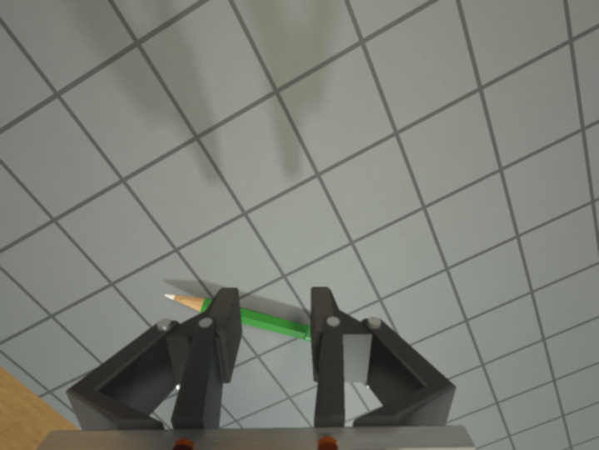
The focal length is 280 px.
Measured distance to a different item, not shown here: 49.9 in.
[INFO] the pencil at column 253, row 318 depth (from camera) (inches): 6.9
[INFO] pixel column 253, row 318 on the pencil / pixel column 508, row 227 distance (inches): 6.6
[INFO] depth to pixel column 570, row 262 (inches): 7.2
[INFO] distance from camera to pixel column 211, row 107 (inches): 5.5
